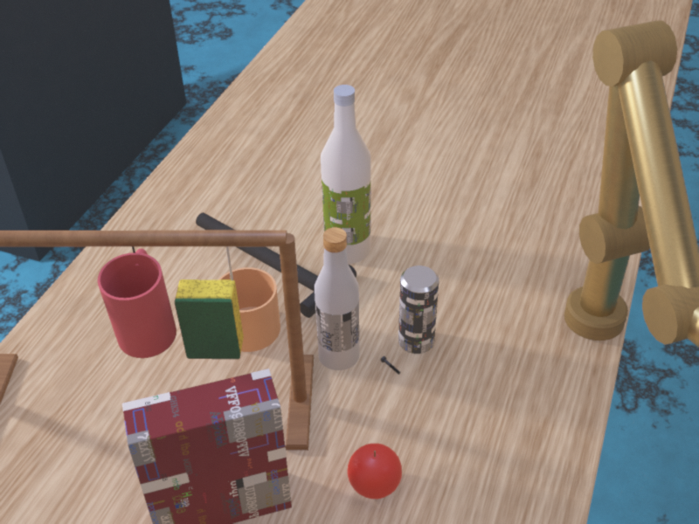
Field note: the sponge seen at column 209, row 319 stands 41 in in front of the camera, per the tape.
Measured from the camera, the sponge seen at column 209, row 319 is 41 in away.
